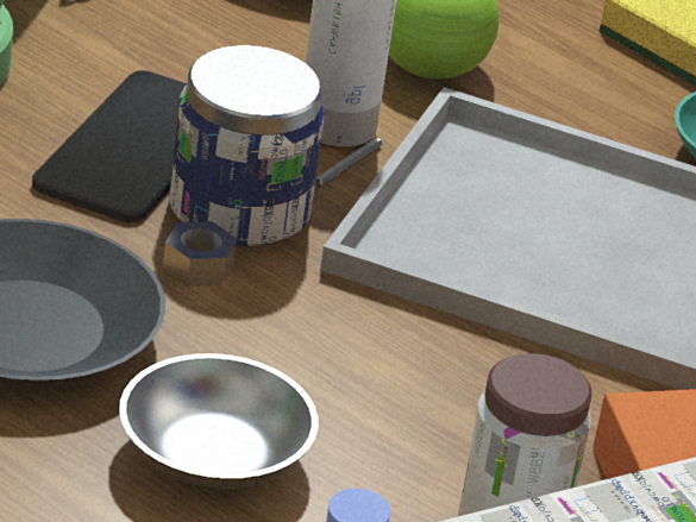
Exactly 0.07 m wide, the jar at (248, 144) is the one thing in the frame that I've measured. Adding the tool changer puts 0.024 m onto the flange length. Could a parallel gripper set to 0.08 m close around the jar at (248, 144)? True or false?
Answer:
True
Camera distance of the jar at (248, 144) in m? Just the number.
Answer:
1.46
